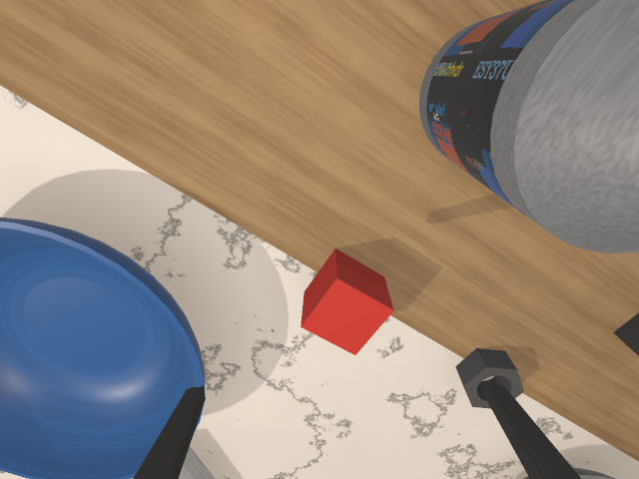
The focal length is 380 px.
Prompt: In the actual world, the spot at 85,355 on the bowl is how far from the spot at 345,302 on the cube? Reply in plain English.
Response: I get 178 mm.

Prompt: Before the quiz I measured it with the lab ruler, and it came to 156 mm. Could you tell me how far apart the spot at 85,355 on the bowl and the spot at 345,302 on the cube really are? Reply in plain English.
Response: The answer is 156 mm.

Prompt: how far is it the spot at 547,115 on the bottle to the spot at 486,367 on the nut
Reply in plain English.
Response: I get 159 mm.

